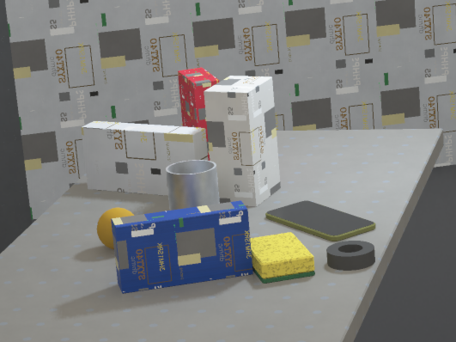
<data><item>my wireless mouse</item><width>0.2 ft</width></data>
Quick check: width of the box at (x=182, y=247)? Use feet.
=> About 0.3 ft across.
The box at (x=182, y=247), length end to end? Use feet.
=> It measures roughly 0.6 ft.
